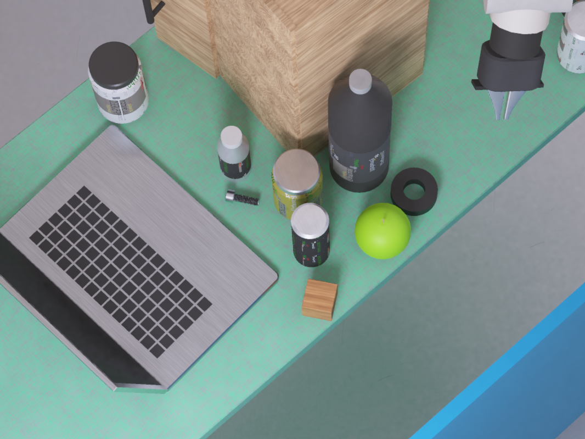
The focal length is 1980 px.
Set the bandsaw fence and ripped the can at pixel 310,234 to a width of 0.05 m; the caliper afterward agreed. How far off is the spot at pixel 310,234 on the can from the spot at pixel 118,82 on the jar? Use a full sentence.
In the real scene, the spot at pixel 118,82 on the jar and the spot at pixel 310,234 on the can are separated by 0.35 m, point to point.
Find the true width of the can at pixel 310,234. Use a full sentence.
Measured across, the can at pixel 310,234 comes to 0.05 m.
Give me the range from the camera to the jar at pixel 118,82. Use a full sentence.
The depth at the jar at pixel 118,82 is 2.75 m.
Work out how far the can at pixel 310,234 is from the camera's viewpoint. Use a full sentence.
Along the camera's viewing axis, the can at pixel 310,234 is 2.68 m out.
